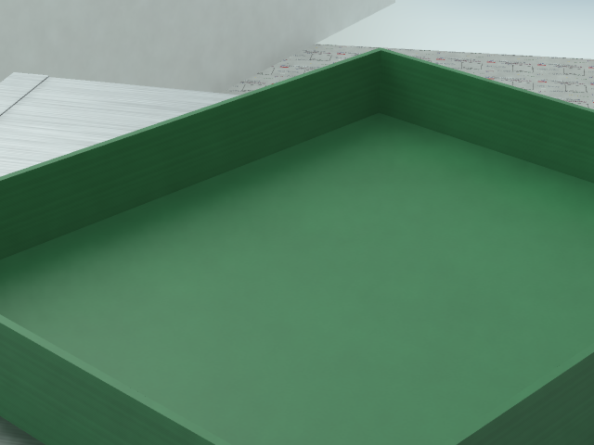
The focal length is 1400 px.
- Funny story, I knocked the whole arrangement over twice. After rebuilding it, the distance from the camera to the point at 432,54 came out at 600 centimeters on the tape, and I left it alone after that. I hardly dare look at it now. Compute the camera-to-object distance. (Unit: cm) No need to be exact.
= 600
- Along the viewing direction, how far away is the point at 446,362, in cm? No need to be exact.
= 43
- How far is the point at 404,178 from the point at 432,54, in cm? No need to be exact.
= 551
